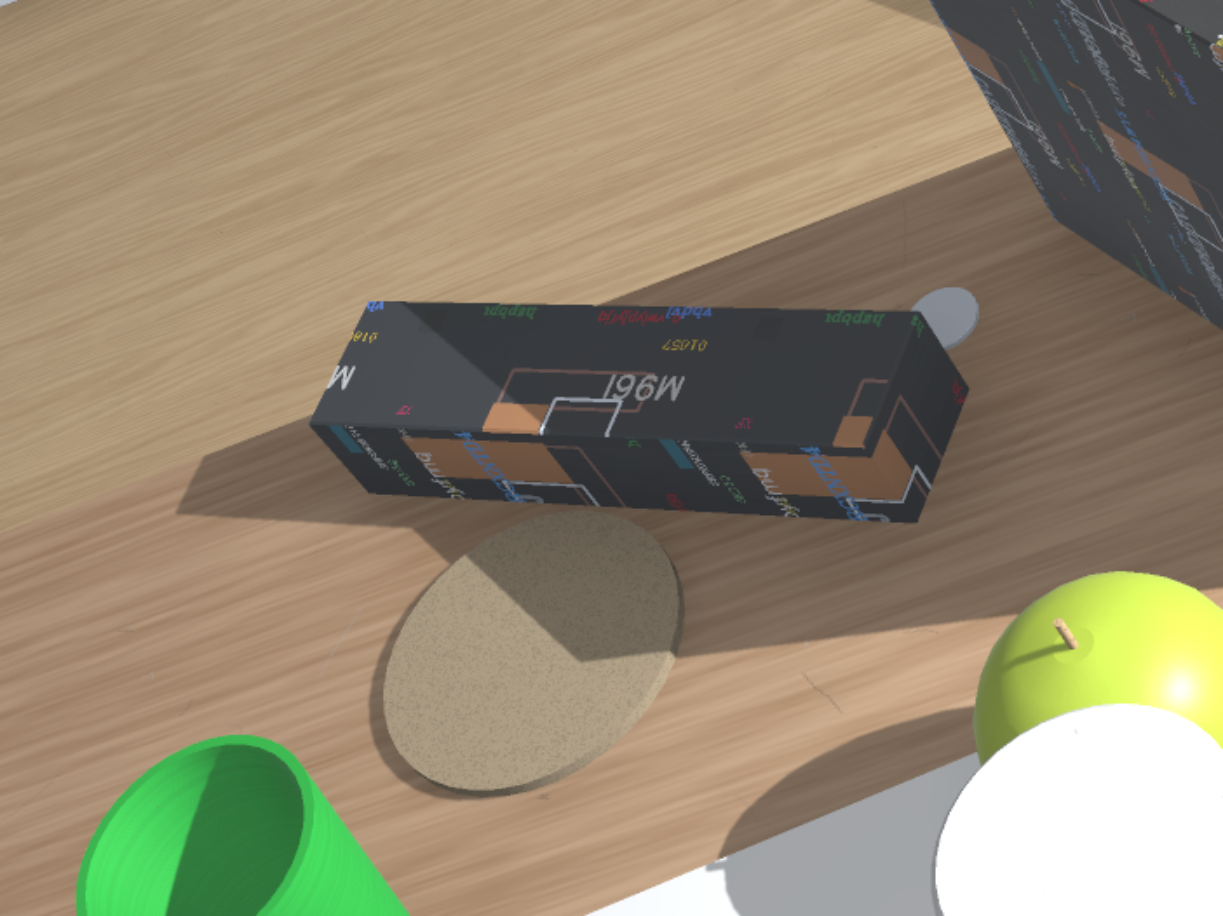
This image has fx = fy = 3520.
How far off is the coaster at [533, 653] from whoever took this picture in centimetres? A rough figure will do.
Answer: Depth: 101 centimeters.
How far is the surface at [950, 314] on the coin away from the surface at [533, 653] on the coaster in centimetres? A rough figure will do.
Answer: It's about 16 centimeters.
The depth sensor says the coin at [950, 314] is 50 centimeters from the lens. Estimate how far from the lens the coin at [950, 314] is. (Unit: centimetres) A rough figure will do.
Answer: The camera is 50 centimeters from the coin at [950, 314].
